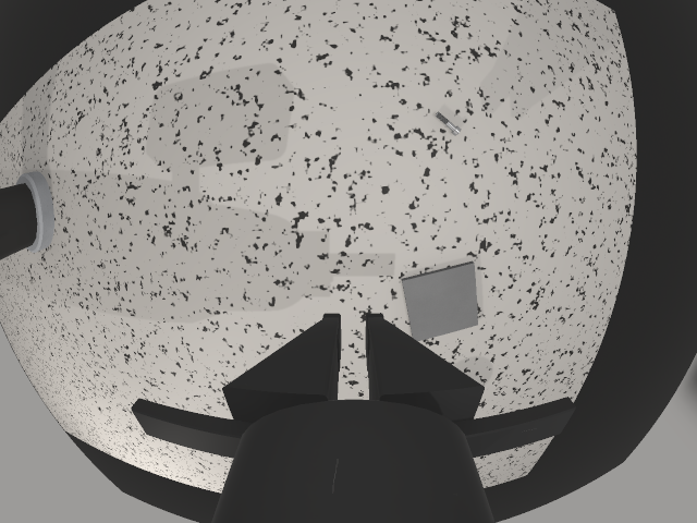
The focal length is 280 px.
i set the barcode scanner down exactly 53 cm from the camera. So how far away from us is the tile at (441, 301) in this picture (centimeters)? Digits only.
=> 19.1
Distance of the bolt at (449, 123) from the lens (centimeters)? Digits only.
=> 15
